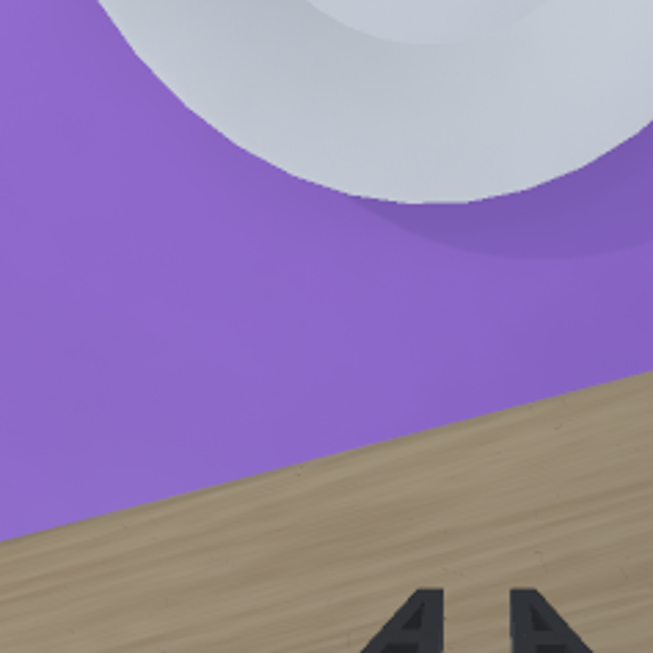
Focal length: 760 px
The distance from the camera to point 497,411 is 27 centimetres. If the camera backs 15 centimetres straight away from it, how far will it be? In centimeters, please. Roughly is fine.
42 centimetres
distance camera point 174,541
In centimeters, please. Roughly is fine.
about 31 centimetres
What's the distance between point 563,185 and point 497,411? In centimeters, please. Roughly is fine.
about 8 centimetres
